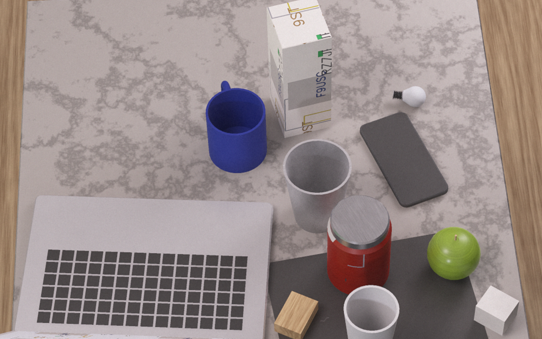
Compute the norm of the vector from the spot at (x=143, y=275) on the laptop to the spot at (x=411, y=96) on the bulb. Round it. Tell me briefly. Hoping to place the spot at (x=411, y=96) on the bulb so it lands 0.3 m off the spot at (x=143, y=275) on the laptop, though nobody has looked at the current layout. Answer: About 0.5 m.
